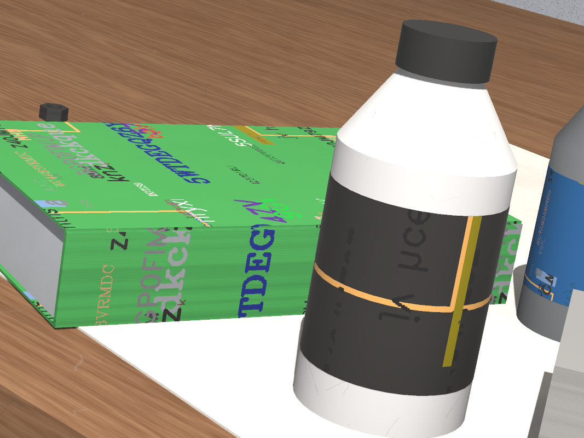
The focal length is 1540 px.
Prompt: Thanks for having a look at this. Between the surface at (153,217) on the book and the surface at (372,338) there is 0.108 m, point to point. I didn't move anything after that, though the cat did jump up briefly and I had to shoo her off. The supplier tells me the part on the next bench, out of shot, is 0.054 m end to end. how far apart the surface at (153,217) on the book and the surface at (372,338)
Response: 0.108 m

